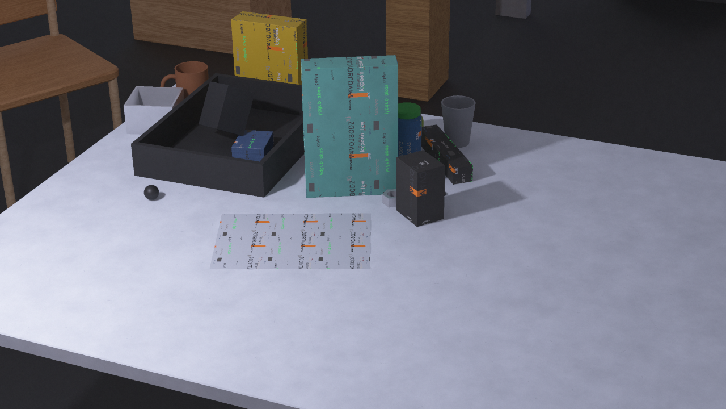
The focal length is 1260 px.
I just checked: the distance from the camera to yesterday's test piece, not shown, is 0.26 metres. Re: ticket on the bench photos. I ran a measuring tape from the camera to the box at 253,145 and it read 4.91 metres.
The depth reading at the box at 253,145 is 4.91 metres.
